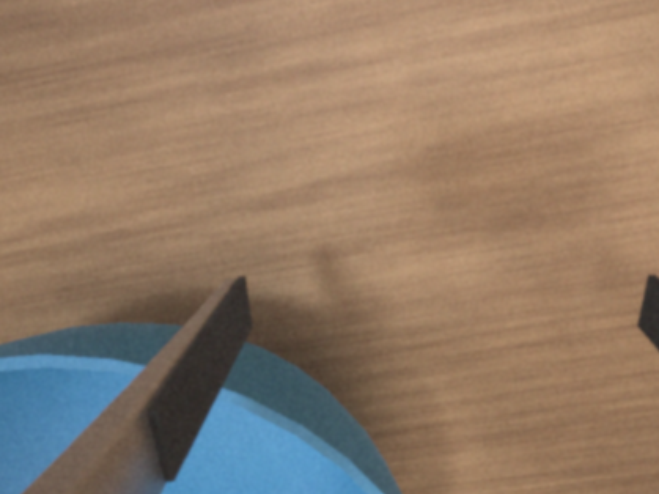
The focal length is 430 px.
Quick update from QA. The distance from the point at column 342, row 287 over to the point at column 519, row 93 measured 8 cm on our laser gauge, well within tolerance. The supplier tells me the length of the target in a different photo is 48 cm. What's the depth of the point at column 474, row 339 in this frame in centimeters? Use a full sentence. Along the camera's viewing axis, the point at column 474, row 339 is 14.3 cm out.
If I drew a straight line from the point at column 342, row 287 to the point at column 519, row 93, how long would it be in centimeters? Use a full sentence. Between the point at column 342, row 287 and the point at column 519, row 93, the distance is 8 cm.
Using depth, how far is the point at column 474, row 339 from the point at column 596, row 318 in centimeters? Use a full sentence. Measured in 3D, the distance from the point at column 474, row 339 to the point at column 596, row 318 is 4.1 cm.
